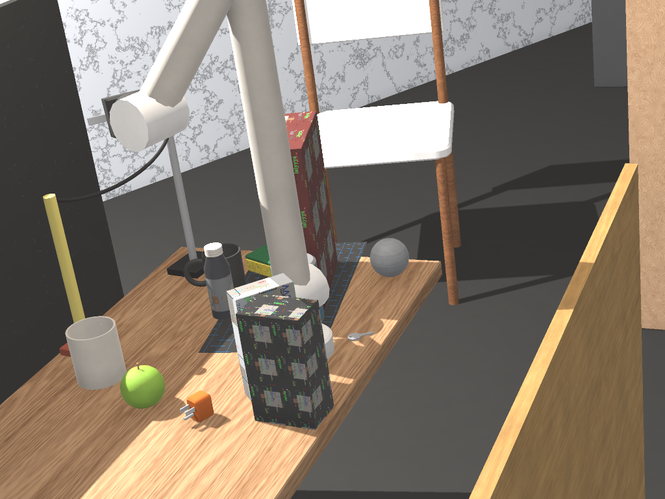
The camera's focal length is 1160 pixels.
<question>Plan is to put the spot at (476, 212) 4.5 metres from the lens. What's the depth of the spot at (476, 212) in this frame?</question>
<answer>3.78 metres</answer>
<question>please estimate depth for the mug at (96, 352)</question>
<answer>1.77 metres</answer>
